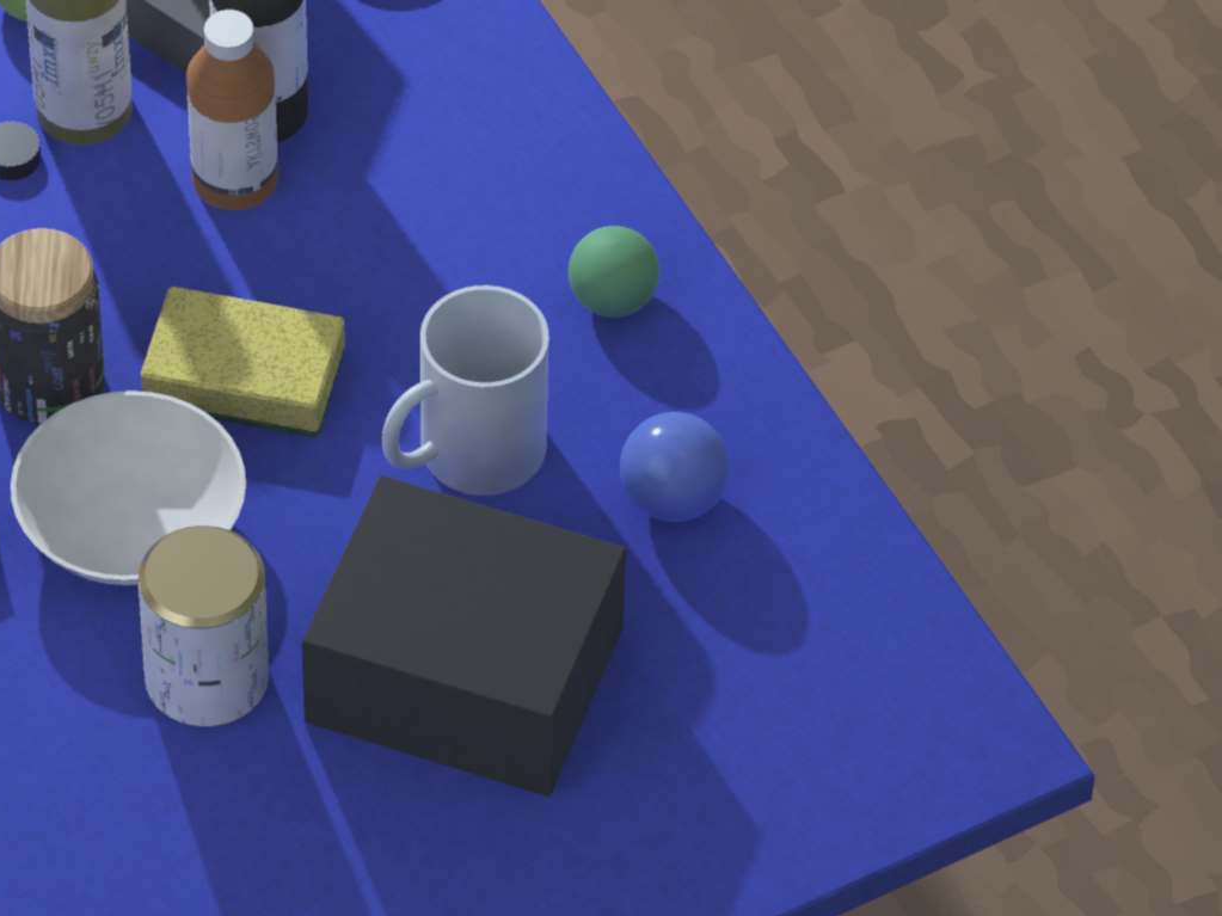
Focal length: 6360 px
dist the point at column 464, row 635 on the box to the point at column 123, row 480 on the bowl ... 28 centimetres
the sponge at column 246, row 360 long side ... 12 centimetres
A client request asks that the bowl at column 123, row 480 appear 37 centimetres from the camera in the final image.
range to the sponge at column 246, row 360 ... 391 centimetres
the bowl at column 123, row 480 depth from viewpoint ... 389 centimetres
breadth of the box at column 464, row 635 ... 17 centimetres
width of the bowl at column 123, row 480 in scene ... 14 centimetres
